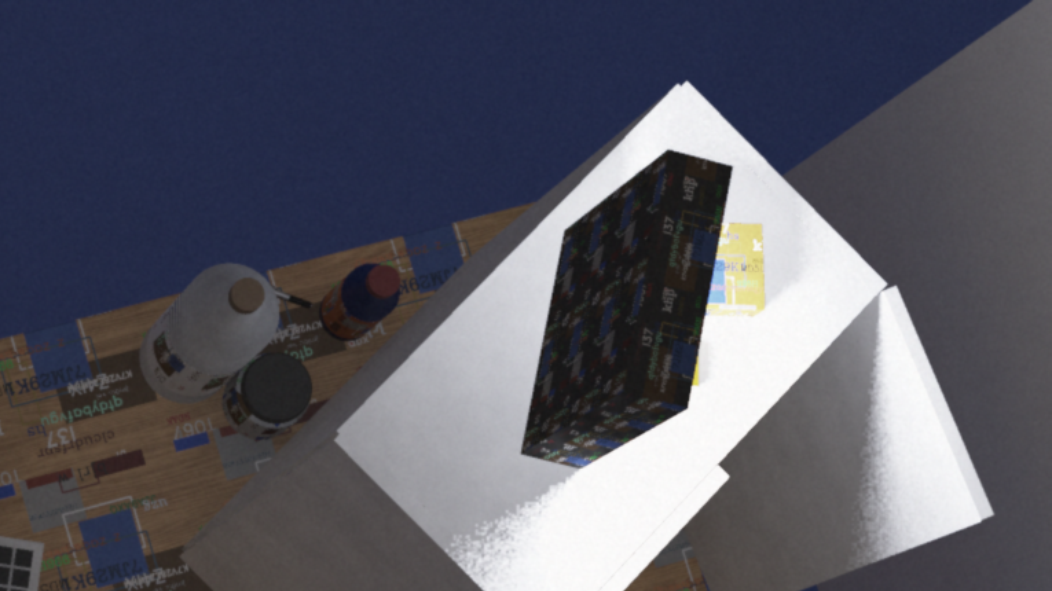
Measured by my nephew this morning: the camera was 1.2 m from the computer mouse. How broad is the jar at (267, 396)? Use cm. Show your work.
Distance from the camera ≈ 369.1 cm
Opposite edges: (242, 368), (292, 423)
Span in pixels = √((292 − 242)² + (423 − 368)²) = 74 px
Focal length ≈ 3970 px
Real span = distance from the camera × span in pixels ÷ focal length = 369.1 × 74 ÷ 3970 = 6.9 cm
